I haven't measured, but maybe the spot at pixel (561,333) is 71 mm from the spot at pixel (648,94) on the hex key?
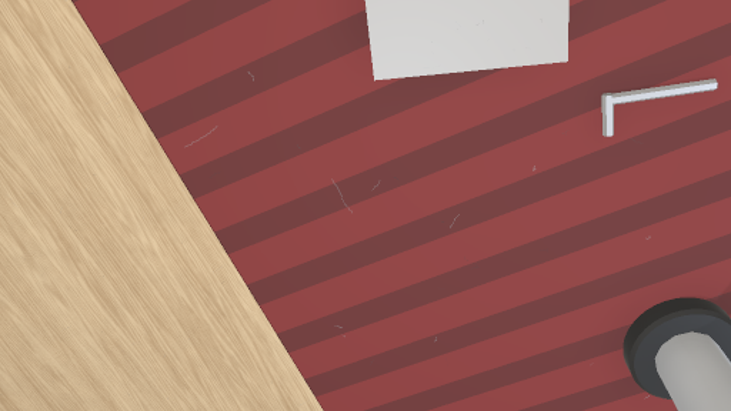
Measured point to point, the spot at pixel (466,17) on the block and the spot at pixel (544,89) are 119 mm apart.
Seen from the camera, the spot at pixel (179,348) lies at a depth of 1321 mm.
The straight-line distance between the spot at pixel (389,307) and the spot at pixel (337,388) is 96 mm.
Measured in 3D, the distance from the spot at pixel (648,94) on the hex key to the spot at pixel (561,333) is 204 mm.
